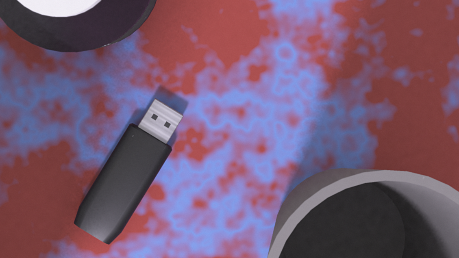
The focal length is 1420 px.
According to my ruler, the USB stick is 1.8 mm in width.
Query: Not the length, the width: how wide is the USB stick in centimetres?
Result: I think there's been a mix-up: it looks like 1.8 cm, not 1.8 mm.
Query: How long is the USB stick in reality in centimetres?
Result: 5.3 cm
